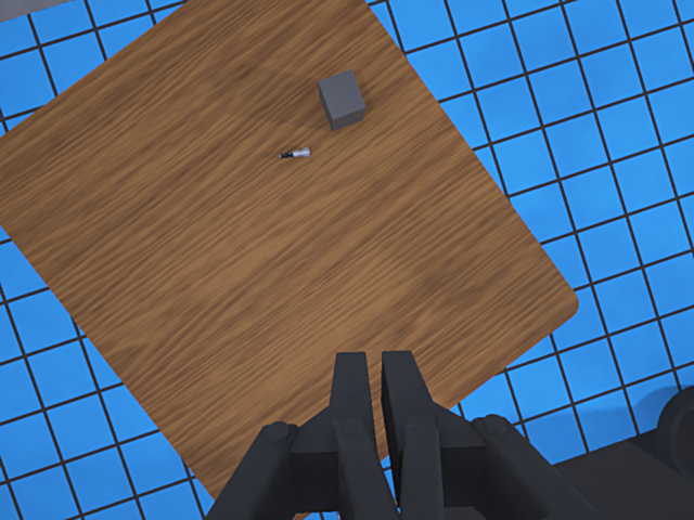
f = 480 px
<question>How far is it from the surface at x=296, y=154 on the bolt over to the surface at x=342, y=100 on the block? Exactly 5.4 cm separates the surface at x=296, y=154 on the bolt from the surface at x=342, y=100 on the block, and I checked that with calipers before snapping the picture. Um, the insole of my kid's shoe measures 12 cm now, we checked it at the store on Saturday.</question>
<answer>5.4 cm</answer>
